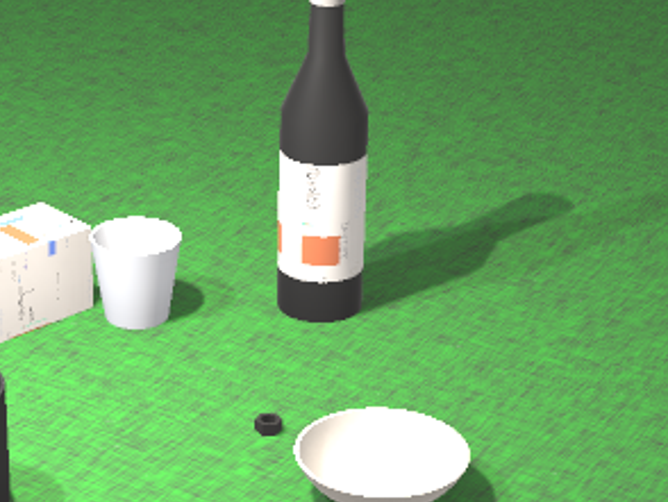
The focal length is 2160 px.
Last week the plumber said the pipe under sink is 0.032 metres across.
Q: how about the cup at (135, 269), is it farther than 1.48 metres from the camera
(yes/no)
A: yes
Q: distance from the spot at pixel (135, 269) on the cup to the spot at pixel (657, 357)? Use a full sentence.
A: Measured in 3D, the distance from the spot at pixel (135, 269) on the cup to the spot at pixel (657, 357) is 0.46 metres.
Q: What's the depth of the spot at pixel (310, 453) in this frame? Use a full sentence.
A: The camera depth at the spot at pixel (310, 453) is 1.65 metres.
